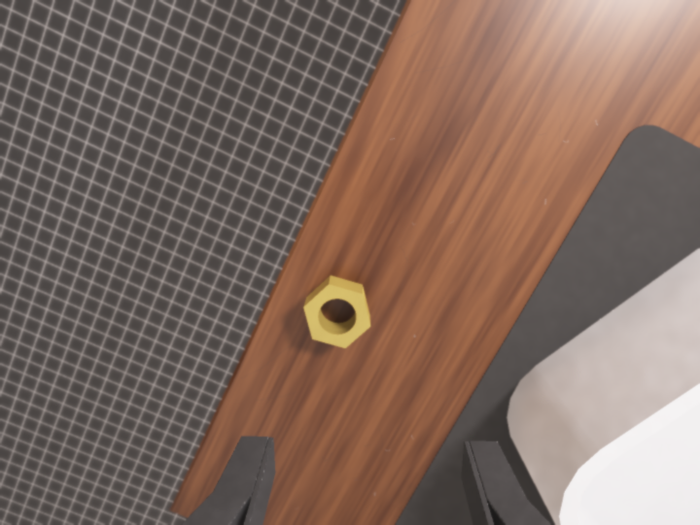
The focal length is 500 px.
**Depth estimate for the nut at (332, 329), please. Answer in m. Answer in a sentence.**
It's about 0.276 meters away.

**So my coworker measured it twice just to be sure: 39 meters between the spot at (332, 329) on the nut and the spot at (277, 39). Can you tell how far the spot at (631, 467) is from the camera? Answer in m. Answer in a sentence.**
The depth is 0.303 meters.

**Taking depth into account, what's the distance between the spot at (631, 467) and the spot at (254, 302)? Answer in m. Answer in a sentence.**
The distance is about 1.019 meters.

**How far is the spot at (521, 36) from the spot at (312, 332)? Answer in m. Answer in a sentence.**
I get 0.182 meters.

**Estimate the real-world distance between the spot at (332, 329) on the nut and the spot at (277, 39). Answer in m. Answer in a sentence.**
About 0.973 meters, going by the photo. Is 39 meters a typo?

